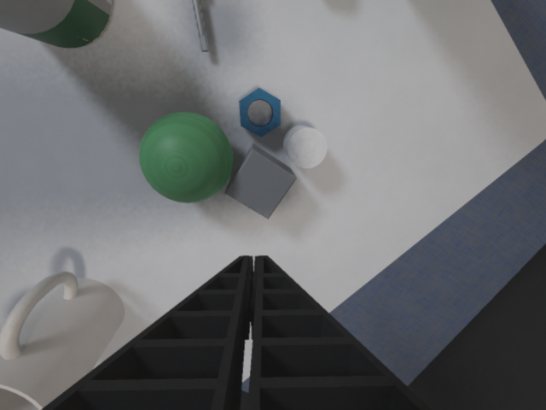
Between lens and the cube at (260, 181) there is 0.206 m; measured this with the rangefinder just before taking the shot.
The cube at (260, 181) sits 0.206 m from the camera.
